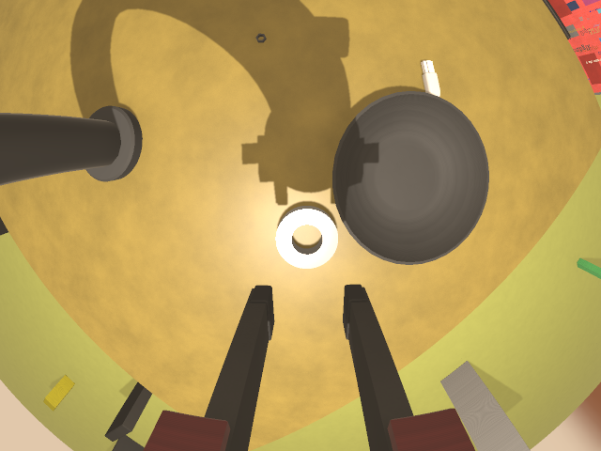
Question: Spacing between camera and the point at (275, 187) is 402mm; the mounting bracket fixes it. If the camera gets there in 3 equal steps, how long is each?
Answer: That would be 134mm.

